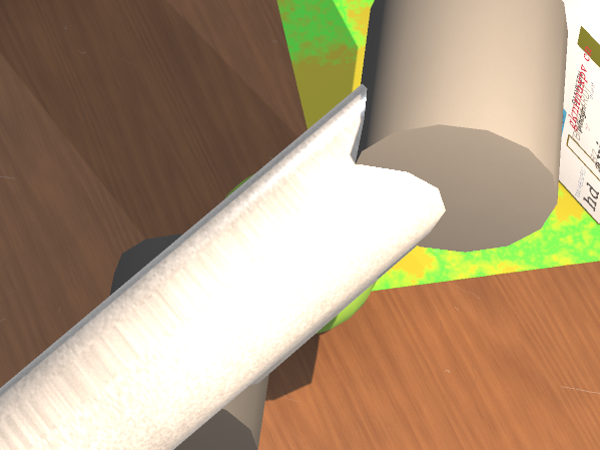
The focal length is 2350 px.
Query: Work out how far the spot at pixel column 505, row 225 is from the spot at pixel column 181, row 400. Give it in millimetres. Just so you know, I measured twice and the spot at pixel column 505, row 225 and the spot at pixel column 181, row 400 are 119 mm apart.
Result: 119
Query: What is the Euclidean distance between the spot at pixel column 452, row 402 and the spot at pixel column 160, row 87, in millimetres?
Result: 241
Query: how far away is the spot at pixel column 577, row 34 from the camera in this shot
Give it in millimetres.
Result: 1133
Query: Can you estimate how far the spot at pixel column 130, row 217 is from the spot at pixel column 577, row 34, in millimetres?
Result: 245
